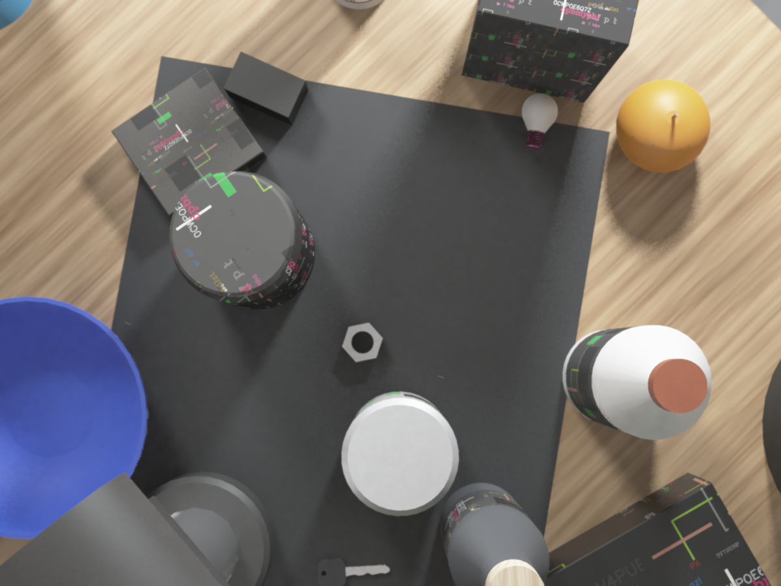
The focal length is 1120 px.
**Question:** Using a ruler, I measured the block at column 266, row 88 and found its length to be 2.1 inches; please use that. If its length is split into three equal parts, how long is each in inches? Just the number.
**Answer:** 0.7

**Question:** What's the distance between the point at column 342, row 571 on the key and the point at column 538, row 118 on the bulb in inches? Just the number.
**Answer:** 13.6

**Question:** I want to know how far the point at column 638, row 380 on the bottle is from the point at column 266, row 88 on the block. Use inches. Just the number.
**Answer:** 13

